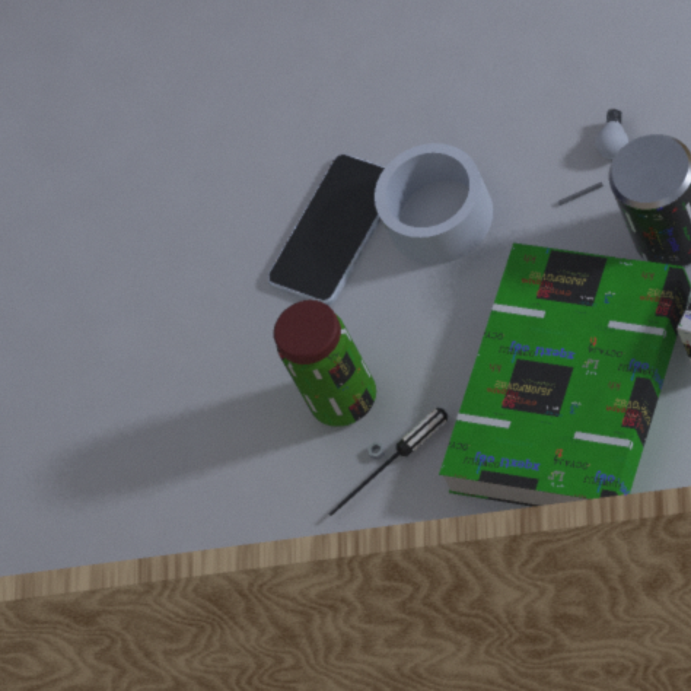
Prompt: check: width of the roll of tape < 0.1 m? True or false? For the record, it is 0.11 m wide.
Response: False

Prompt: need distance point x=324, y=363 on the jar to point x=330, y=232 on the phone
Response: A string stretched from point x=324, y=363 on the jar to point x=330, y=232 on the phone would measure 0.25 m.

